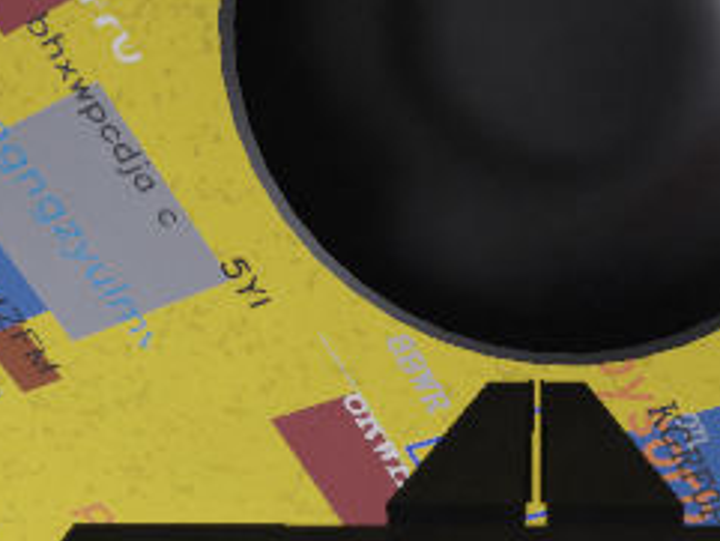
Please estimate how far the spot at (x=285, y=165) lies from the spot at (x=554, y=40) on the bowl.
6 cm
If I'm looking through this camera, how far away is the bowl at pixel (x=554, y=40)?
17.5 cm
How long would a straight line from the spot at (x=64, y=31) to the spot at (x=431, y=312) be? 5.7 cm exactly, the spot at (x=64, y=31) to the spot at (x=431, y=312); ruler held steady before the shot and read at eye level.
5.7 cm
